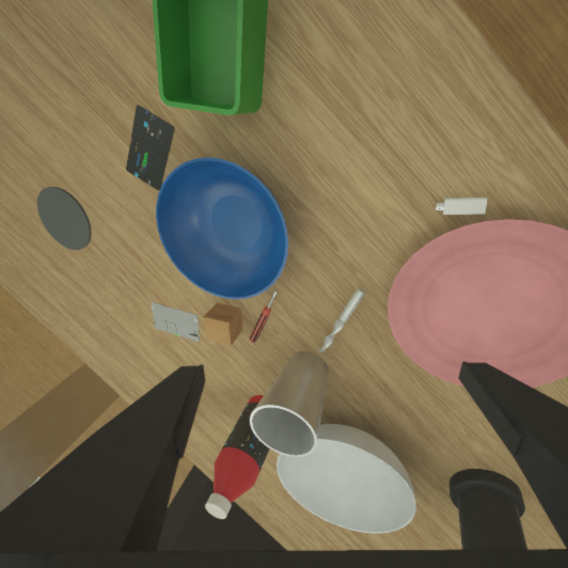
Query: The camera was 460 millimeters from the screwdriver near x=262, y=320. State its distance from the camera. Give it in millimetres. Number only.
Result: 460
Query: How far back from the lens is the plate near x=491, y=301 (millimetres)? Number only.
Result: 351
